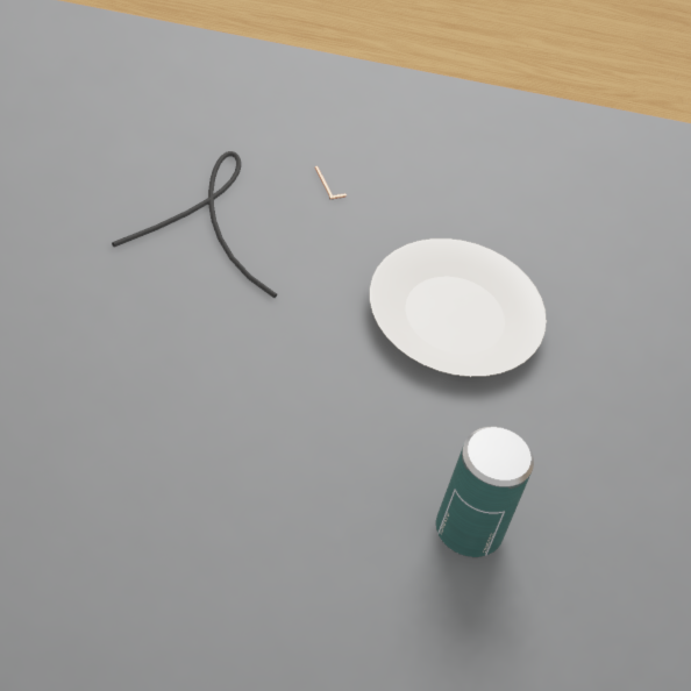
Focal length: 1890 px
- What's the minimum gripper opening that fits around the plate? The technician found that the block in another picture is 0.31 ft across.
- 0.6 ft.
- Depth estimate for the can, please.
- 5.5 ft.
